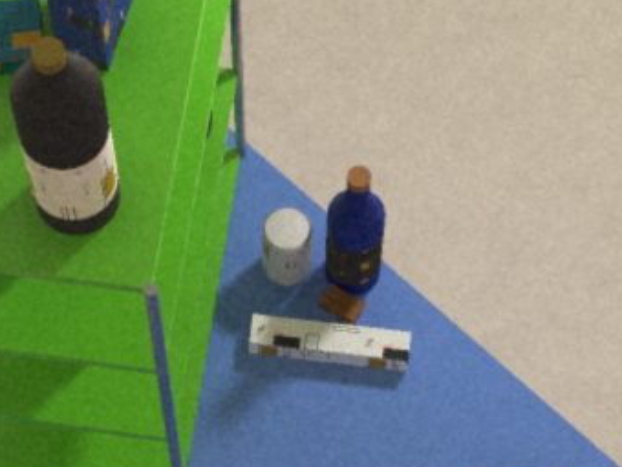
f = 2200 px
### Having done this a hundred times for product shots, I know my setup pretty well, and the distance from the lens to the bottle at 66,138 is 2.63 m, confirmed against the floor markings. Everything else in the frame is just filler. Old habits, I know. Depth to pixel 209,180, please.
The depth is 3.6 m.

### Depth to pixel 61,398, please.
3.44 m.

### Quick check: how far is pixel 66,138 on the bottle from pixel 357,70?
Straight line: 2.8 m.

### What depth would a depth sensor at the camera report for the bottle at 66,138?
The camera is 2.63 m from the bottle at 66,138.

